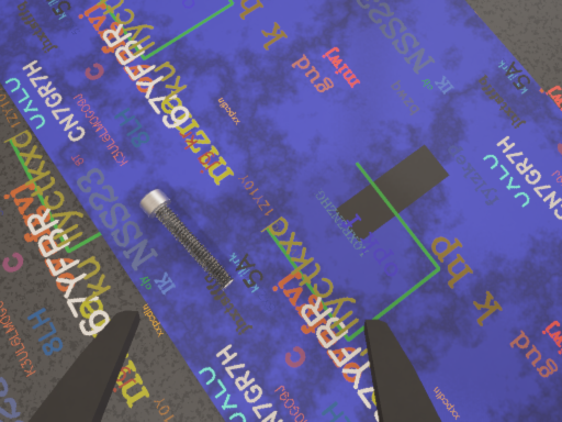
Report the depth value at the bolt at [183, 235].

23.4cm

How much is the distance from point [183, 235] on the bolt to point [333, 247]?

8.8cm

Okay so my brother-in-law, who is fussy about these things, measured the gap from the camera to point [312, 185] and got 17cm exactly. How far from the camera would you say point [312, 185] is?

17cm

